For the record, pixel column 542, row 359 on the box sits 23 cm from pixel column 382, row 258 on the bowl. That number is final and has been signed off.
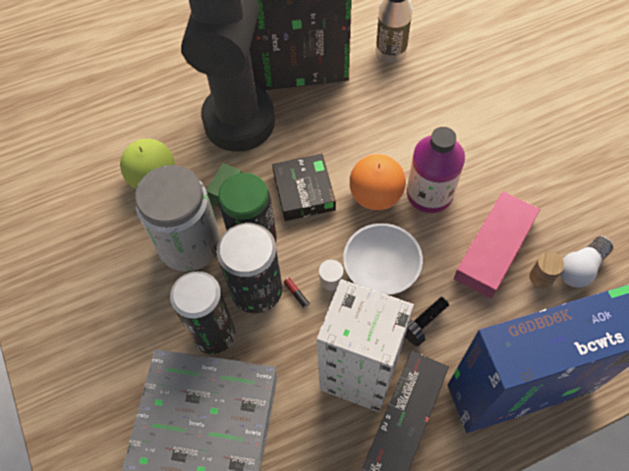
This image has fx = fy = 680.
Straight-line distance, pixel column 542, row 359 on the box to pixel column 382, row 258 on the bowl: 23 cm.
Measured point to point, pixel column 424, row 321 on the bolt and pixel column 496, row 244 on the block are 11 cm apart.
